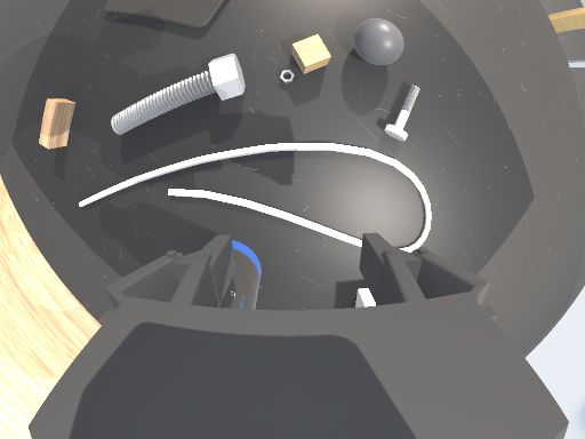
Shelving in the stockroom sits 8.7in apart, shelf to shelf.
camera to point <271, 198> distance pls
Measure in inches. About 7.7in.
